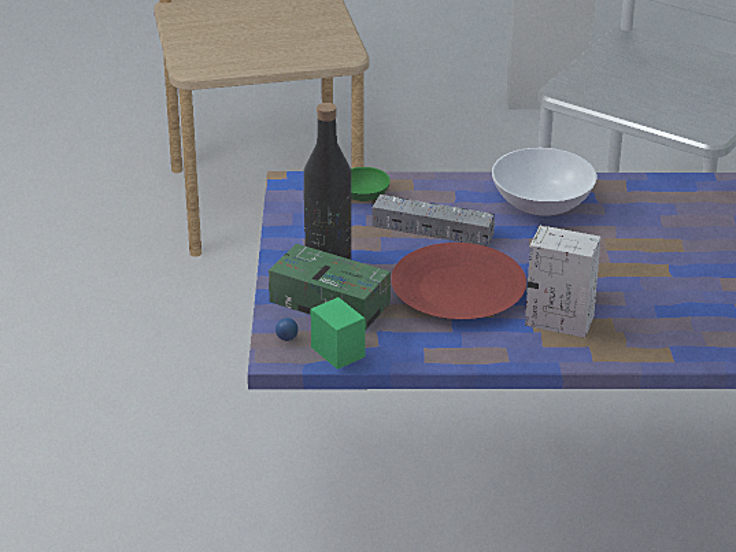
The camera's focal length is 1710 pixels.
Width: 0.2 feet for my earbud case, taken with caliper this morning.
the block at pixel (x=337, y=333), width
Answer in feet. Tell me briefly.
0.3 feet wide.
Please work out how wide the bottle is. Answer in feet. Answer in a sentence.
It measures about 0.2 feet.
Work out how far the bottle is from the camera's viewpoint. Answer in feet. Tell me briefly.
Looks like 8.8 feet.
